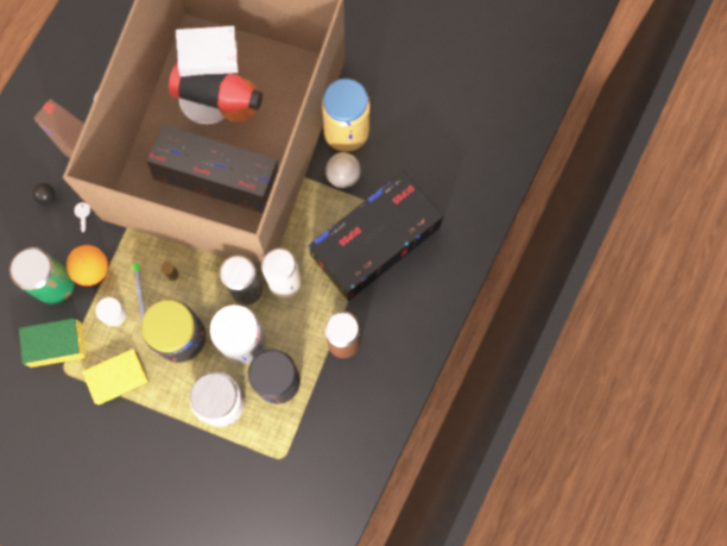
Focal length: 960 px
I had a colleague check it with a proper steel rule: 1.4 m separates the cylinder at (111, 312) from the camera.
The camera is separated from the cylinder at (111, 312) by 1.4 m.
